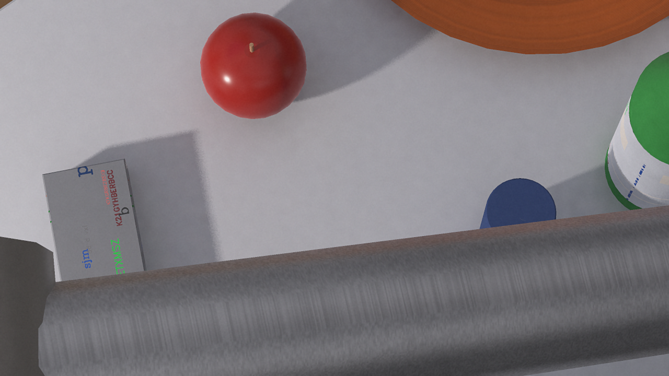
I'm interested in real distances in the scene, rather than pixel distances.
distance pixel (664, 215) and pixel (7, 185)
roughly 46cm

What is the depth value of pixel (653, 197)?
roughly 129.7cm

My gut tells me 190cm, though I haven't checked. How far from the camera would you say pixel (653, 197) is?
roughly 129.7cm

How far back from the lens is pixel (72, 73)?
roughly 136.1cm

